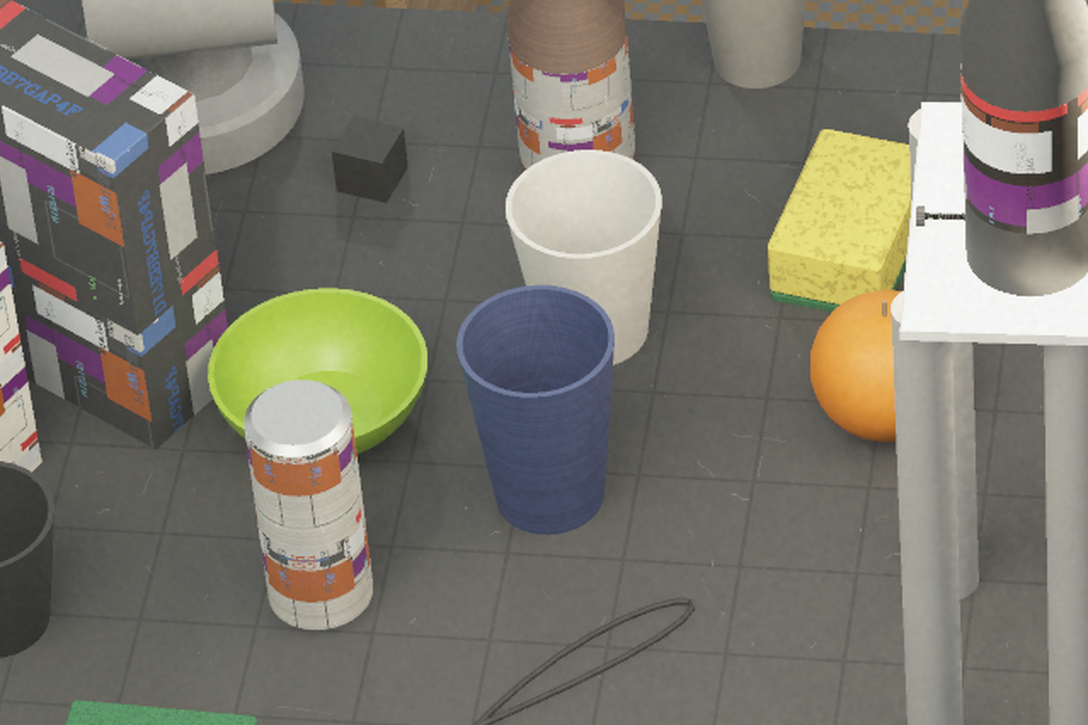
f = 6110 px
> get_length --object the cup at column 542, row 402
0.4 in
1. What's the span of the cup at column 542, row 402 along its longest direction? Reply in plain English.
I think there's been a mix-up: it looks like 0.4ft, not 0.4 in.
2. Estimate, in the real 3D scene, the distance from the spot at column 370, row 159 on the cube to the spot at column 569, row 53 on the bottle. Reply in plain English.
roughly 0.5ft
